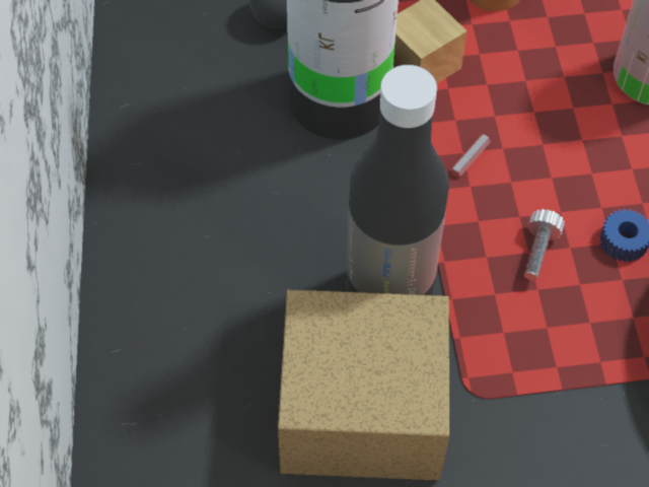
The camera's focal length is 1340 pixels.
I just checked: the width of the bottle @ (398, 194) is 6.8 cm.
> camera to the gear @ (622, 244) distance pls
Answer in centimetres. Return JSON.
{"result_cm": 107.6}
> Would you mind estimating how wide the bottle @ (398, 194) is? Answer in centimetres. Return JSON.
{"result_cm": 6.8}
